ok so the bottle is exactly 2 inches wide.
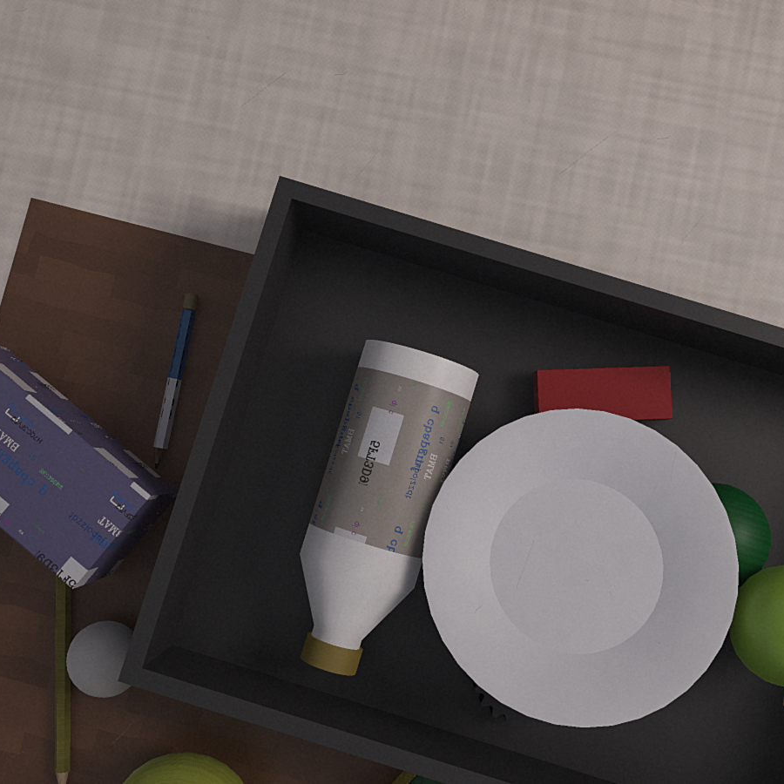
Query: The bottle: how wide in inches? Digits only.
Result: 2
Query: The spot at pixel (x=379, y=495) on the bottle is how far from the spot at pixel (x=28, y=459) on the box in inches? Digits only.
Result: 6
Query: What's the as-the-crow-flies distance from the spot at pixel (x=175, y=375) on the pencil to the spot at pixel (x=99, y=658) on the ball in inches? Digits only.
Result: 5.4
